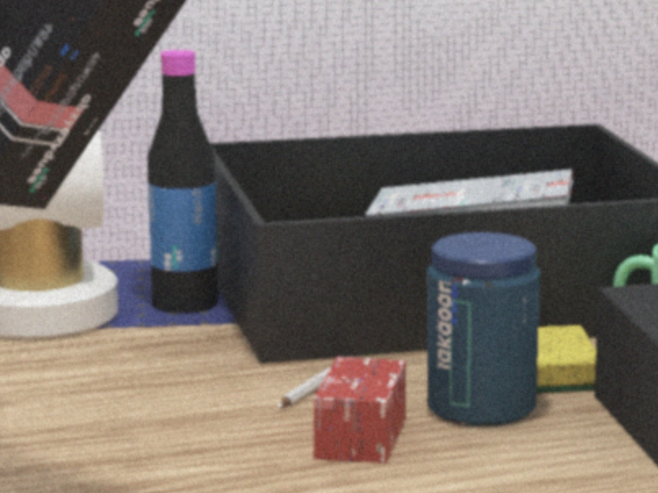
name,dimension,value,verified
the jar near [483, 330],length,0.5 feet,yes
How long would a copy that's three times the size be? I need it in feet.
1.5 feet.
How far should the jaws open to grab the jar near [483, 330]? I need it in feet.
Approximately 0.3 feet.
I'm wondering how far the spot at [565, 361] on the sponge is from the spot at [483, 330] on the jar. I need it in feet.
Approximately 0.4 feet.
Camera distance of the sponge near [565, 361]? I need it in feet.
Approximately 5.6 feet.
